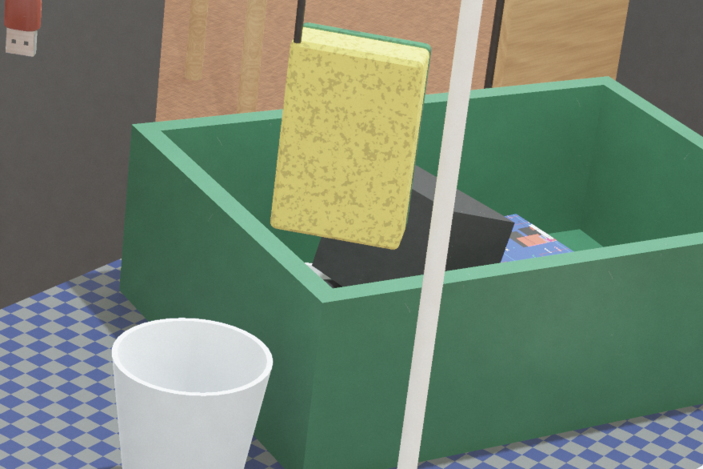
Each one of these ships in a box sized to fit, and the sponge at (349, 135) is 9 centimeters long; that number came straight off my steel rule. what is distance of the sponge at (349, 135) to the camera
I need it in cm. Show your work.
Real size ≈ 9.0 cm, as given
Edges: (334, 238), (363, 32)
Size in pixels = √((363 - 334)² + (238 - 32)²) = 208 px
Focal length ≈ 2210 px
Distance from the camera = focal length × real size / size in pixels = 2210 × 9.0 / 208 = 95.6 cm
